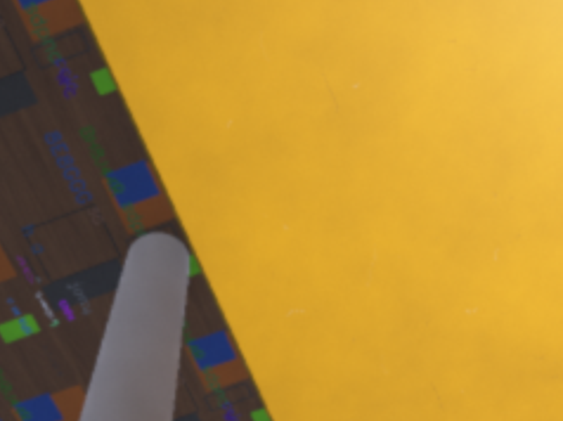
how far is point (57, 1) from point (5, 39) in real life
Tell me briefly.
~8.4 cm
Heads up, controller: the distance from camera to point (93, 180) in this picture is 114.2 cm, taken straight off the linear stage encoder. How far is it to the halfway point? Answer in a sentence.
It works out to 57.1 cm.
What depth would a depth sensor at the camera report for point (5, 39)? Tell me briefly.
106.3 cm from the camera.
